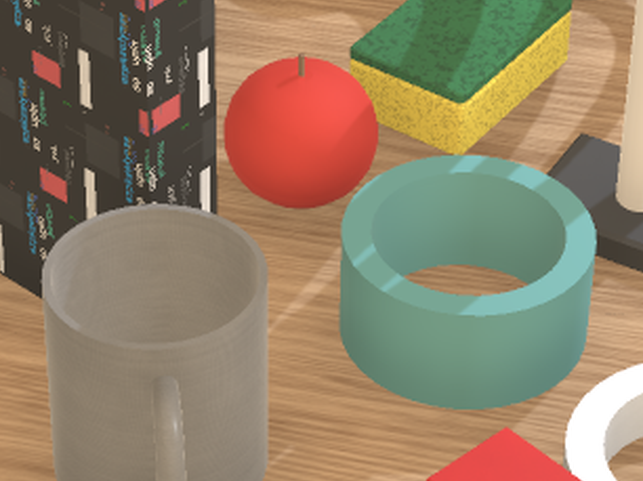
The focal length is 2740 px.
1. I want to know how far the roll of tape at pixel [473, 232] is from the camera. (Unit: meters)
Approx. 1.111 meters.
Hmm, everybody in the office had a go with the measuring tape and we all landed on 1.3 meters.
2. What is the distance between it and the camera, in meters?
1.3 meters.
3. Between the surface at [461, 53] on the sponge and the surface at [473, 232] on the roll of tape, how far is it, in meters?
Approx. 0.12 meters.
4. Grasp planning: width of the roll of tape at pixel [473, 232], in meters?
Approx. 0.112 meters.
